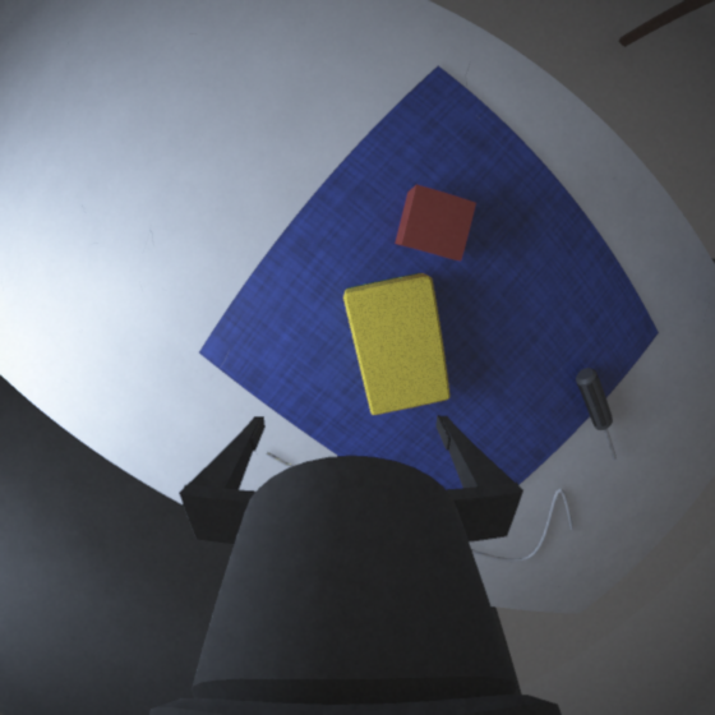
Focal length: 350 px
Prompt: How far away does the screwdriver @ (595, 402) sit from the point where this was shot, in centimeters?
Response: 28.1 centimetres.

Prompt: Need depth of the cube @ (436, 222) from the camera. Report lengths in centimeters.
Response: 21.5 centimetres.

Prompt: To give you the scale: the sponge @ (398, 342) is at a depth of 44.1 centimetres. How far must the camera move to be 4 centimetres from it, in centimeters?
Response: 40.1 centimetres.

